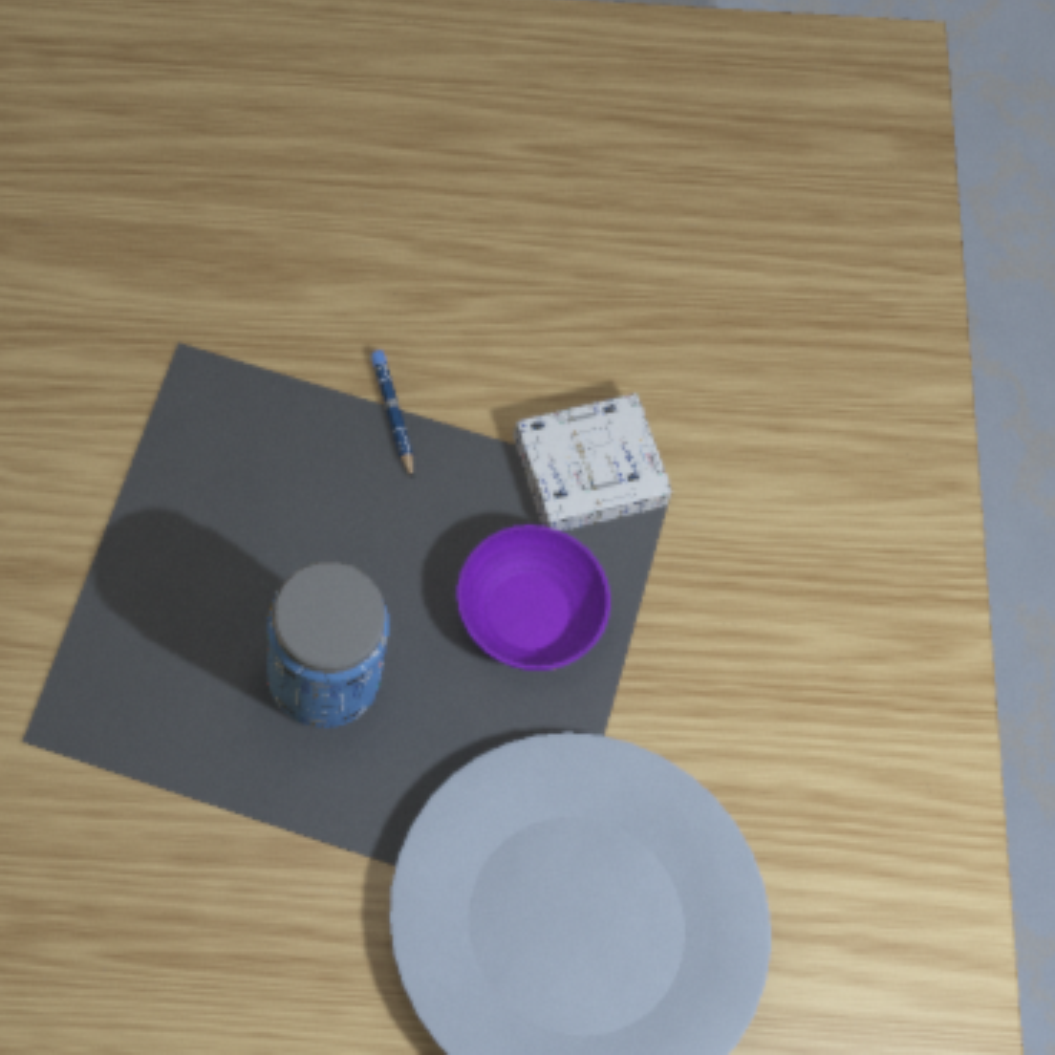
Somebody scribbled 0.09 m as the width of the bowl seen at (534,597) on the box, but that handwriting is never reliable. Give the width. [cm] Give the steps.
Depth ~ 154.8 cm
Edge pixels: (460, 597), (609, 597)
Size in the image = 609 - 460 = 149 px
Focal length ~ 2210 px
True size = depth * size in the image / focal length = 154.8 * 149 / 2210 = 10.4 cm
